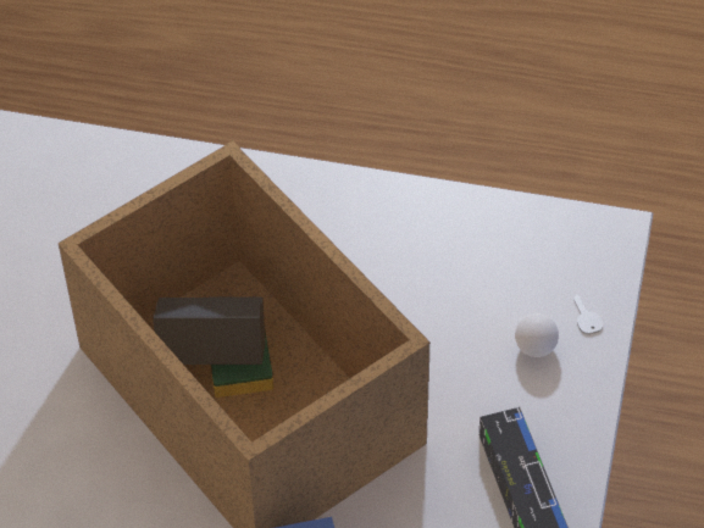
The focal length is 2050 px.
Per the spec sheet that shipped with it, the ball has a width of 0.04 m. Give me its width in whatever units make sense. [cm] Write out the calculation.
True size ~ 4.0 cm (as stated)
There's nothing to calculate: the width is 4.0 cm.
